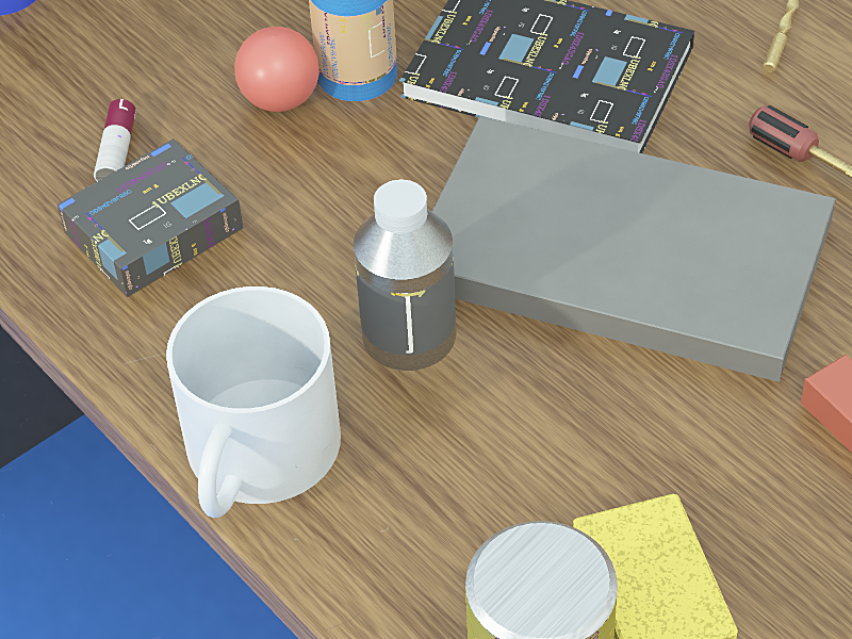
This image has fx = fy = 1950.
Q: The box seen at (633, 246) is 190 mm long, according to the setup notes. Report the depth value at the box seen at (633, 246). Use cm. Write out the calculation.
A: True span = 19.0 cm, as given
Edges: (439, 198), (809, 290)
Span in pixels = sqrt((809 - 439)^2 + (290 - 198)^2) = 381 px
Distance = focal length * true span / span in pixels = 1950 * 19.0 / 381 = 97.2 cm
